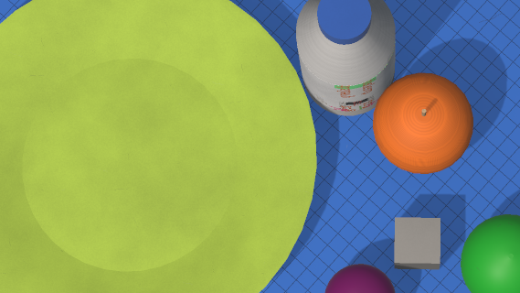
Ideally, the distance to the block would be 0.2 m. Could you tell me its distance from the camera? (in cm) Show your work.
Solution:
Real size ≈ 2.7 cm
Edges: (395, 243), (440, 243)
Apparent size = 440 − 395 = 45 px
Focal length ≈ 2390 px
Depth = focal length × real size ÷ apparent size = 2390 × 2.7 ÷ 45 = 143.4 cm
